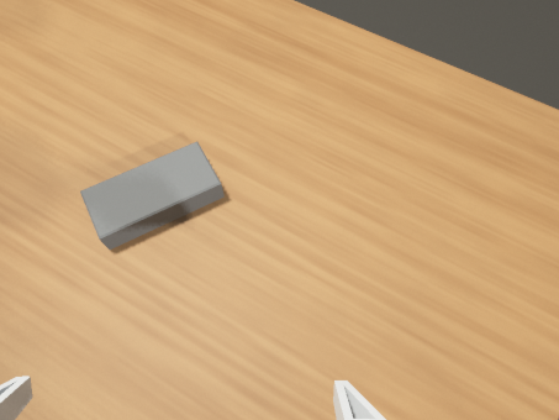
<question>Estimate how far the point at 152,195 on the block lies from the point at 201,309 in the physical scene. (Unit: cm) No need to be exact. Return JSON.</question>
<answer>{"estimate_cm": 6}</answer>
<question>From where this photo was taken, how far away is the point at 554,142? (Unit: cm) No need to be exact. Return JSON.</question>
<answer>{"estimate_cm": 25}</answer>
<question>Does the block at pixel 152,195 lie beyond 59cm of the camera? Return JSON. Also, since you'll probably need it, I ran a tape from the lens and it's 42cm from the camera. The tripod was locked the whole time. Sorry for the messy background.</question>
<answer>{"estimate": false}</answer>
